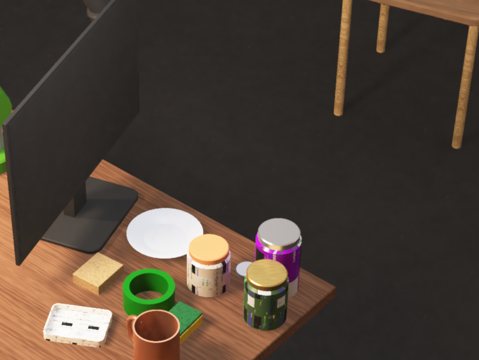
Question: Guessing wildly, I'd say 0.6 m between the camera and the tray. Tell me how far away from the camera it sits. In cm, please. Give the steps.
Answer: Real size: about 12.1 cm
Edge pixels: (47, 321), (108, 329)
Apparent size = sqrt((108 - 47)^2 + (329 - 321)^2) = 62 px
Focal length: about 1520 px
Distance from the camera = focal length * real size / apparent size = 1520 * 12.1 / 62 = 296.6 cm
